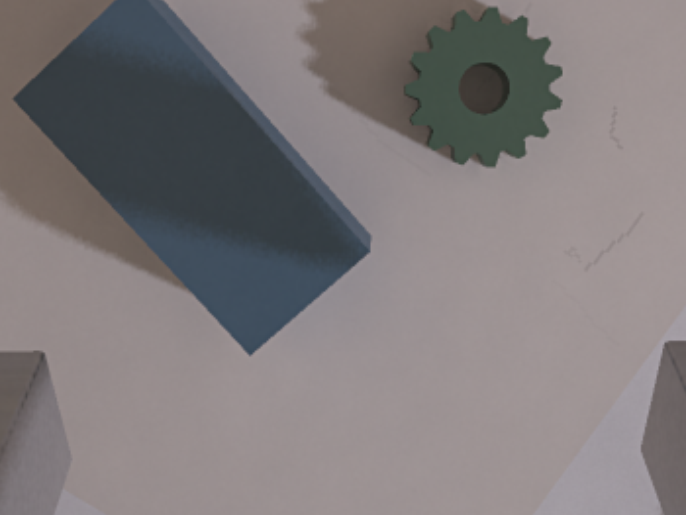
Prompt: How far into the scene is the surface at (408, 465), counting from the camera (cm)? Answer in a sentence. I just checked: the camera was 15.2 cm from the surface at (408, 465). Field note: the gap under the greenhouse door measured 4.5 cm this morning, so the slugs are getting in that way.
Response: It's 15.2 centimetres away.

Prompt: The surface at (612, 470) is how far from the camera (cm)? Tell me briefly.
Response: 15.1 centimetres.

